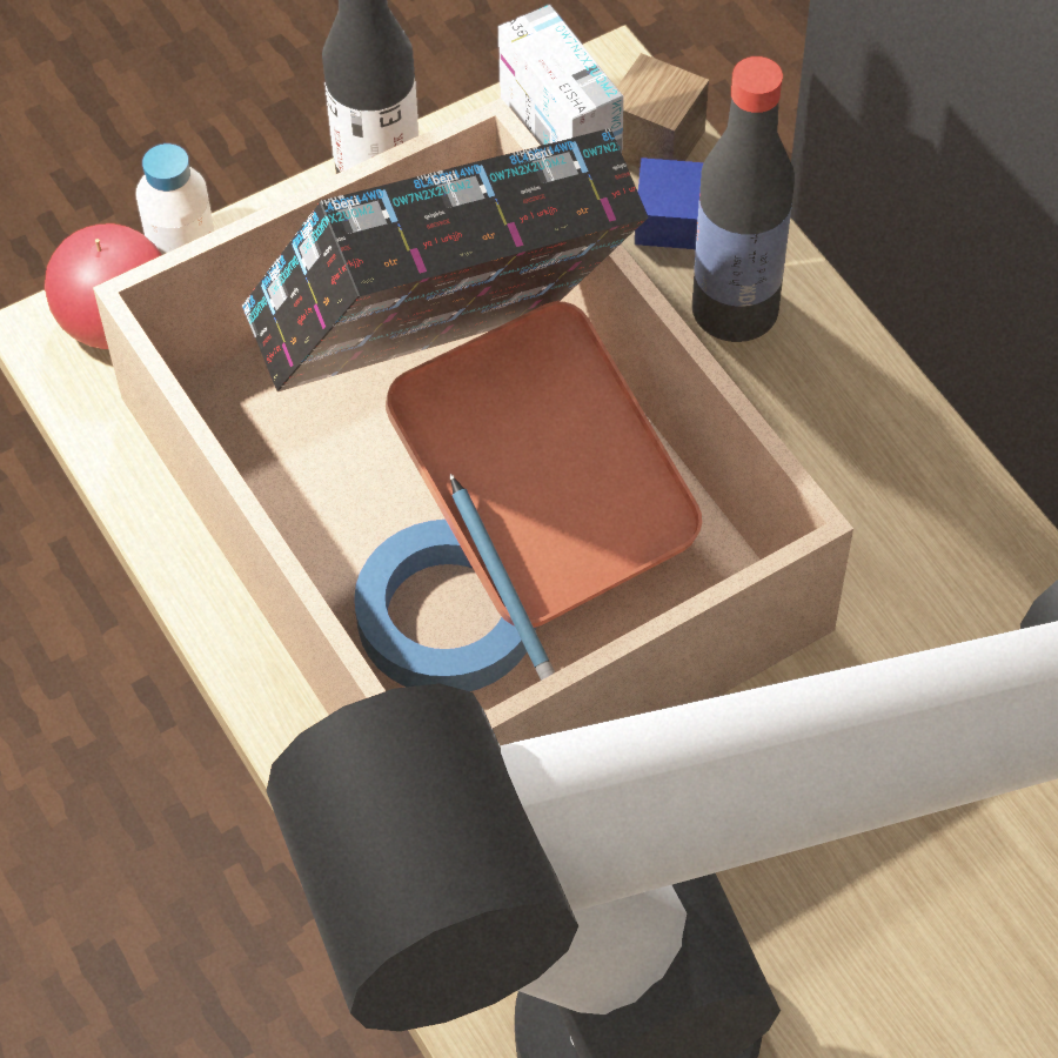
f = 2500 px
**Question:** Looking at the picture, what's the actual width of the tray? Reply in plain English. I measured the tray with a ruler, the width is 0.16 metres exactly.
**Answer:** 0.16 metres

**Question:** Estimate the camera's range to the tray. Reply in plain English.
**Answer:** That's 1.72 metres.

